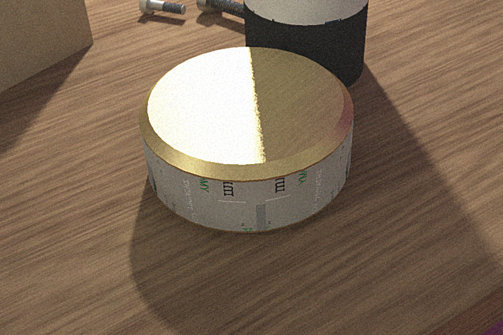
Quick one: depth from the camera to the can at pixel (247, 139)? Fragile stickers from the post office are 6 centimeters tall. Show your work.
Physical span ~ 7.9 cm
Edge pixels: (142, 140), (351, 140)
Span in the image = 351 - 142 = 209 px
Focal length ~ 660 px
Depth = focal length * physical span / span in the image = 660 * 7.9 / 209 = 24.9 cm
